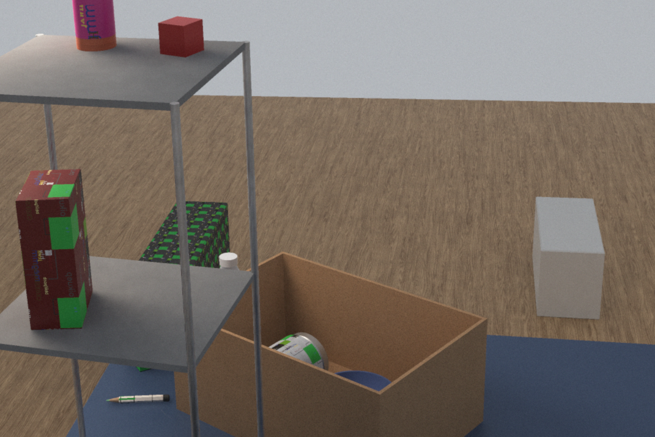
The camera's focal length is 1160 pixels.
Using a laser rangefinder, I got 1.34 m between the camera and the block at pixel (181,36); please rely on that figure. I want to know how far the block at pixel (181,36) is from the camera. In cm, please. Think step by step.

Distance: about 134.0 cm (your figure)
There's nothing to calculate: the depth is 134.0 cm.
